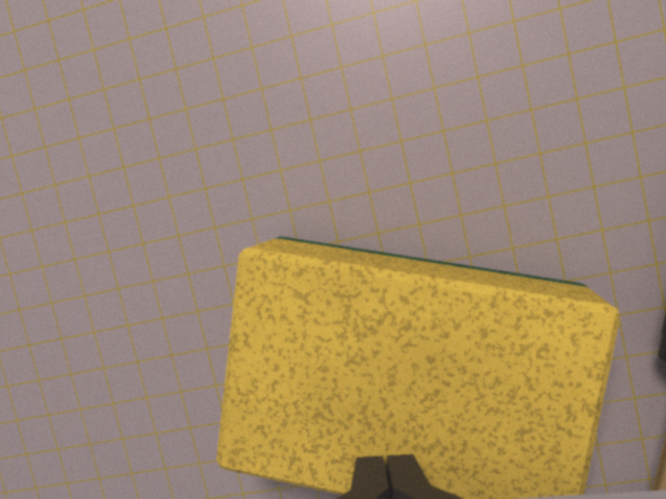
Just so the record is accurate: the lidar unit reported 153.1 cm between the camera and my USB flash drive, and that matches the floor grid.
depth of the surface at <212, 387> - 20.8 cm
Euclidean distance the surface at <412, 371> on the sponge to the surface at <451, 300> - 2.2 cm
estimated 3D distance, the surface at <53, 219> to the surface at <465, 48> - 15 cm
